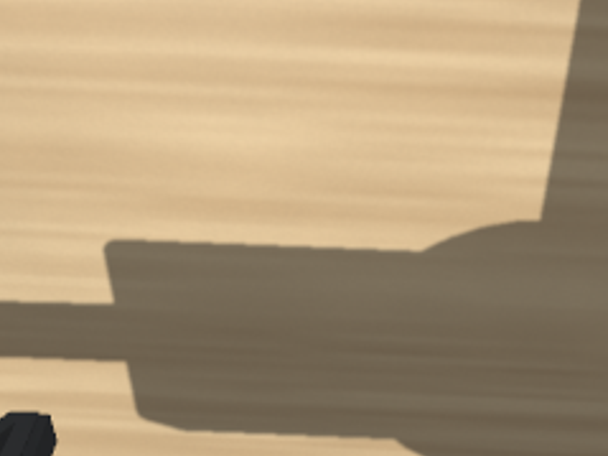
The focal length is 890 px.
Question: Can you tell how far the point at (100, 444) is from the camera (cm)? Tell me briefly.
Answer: 17.4cm.

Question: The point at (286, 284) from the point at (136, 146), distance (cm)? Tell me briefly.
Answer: Just about 3.3cm.

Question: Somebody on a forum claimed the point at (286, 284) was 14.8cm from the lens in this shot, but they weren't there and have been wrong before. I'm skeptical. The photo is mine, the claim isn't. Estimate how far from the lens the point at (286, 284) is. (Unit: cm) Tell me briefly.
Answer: 14.6cm.

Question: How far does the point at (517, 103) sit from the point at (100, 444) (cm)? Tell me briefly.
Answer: Around 10.4cm, point to point.

